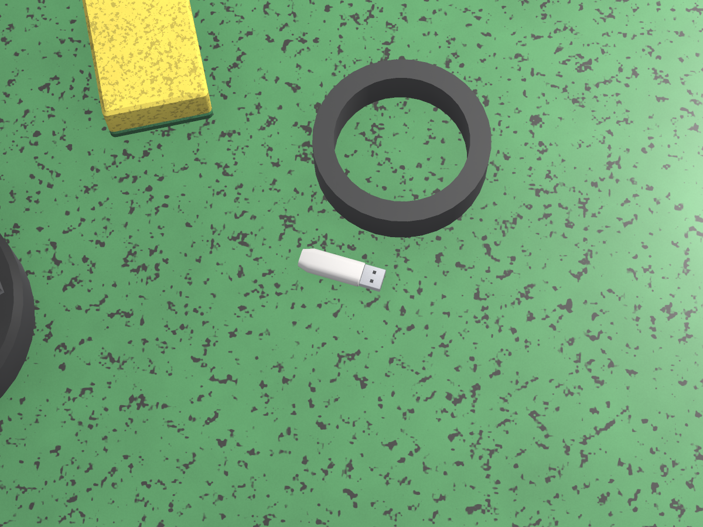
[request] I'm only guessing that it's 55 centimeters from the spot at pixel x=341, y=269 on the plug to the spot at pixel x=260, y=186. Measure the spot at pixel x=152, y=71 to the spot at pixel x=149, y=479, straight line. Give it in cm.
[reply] 22.7
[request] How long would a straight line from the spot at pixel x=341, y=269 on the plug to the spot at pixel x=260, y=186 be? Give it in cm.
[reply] 7.1
